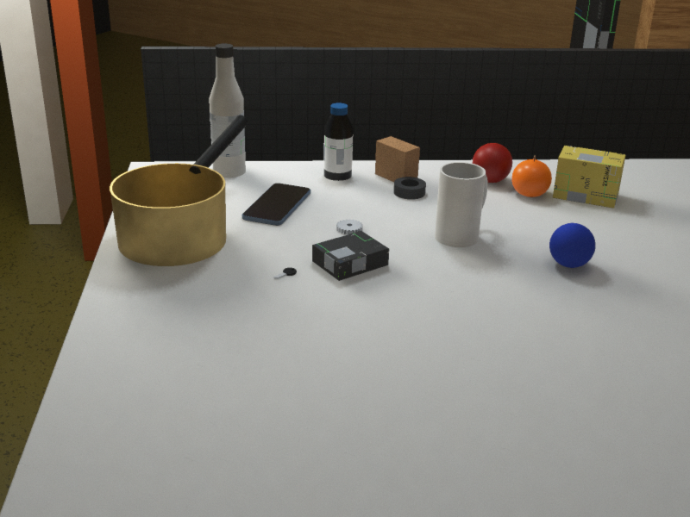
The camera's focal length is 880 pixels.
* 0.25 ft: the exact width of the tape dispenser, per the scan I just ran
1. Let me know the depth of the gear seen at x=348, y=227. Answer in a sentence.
It's 4.6 ft away.
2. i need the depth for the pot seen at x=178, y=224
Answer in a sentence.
It's about 4.1 ft away.
